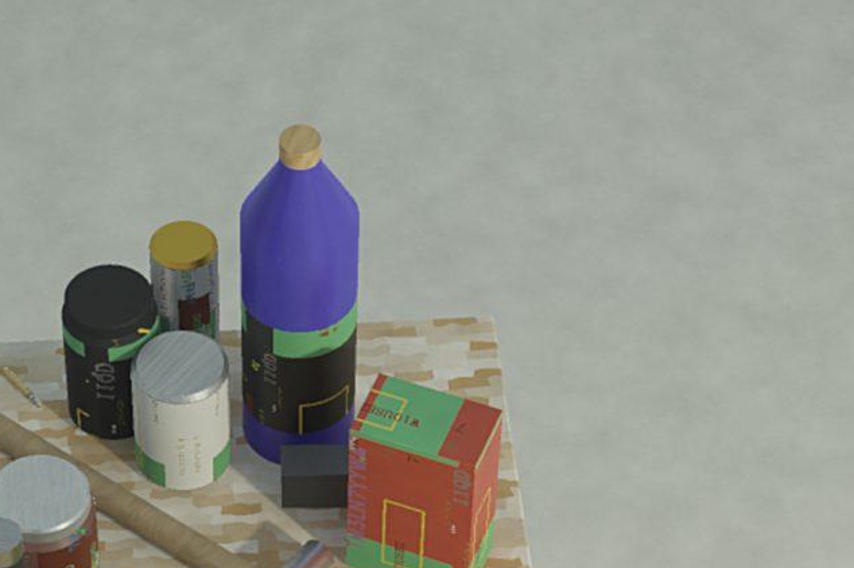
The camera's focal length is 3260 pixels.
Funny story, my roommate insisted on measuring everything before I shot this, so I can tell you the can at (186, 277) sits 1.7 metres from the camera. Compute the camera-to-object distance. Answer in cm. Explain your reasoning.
Depth ≈ 170.0 cm (your figure)
There's nothing to calculate: the depth is 170.0 cm.
